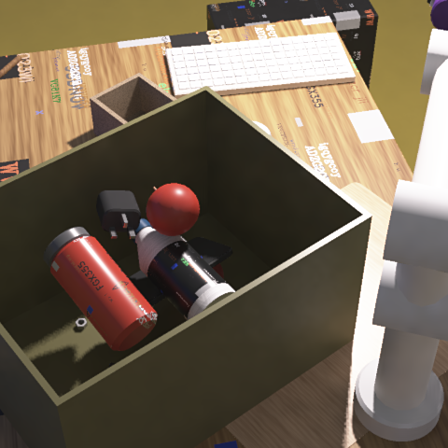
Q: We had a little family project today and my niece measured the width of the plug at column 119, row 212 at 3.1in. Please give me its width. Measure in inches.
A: 3.1in
